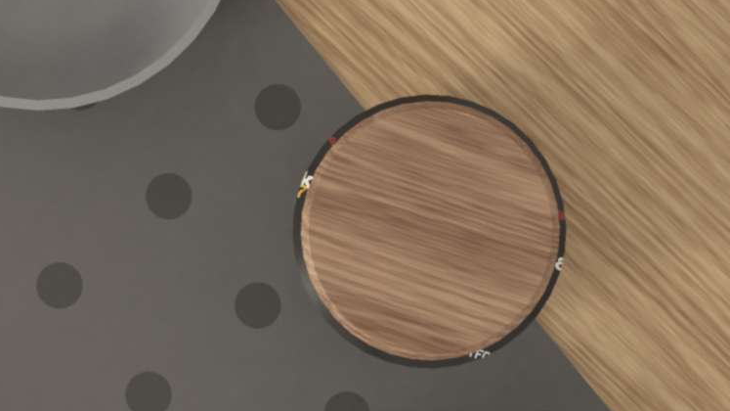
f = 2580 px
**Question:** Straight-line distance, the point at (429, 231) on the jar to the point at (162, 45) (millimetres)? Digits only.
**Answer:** 143

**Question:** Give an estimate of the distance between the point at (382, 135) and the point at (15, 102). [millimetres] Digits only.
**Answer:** 146

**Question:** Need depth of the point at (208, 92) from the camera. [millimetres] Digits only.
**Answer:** 799

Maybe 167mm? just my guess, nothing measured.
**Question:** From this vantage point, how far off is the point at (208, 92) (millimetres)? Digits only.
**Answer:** 799

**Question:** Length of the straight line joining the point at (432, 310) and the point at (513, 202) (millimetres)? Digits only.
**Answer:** 35

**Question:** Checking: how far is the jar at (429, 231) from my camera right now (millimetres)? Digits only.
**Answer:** 668

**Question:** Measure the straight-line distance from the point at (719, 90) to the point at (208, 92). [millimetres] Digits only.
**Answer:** 158

